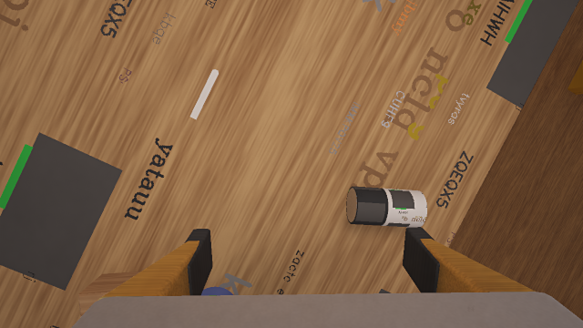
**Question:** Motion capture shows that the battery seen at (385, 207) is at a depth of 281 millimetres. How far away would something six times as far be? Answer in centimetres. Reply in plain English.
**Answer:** It works out to 168.6 cm.

